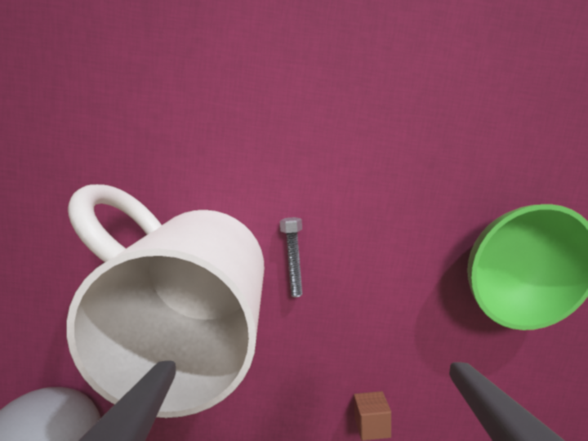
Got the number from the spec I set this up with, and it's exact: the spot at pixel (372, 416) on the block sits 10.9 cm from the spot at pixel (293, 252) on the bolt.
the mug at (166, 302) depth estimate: 19.8 cm.
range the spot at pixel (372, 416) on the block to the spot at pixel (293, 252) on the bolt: 10.9 cm.
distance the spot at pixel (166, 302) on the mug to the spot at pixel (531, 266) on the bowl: 21.6 cm.
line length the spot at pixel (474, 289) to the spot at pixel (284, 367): 12 cm.
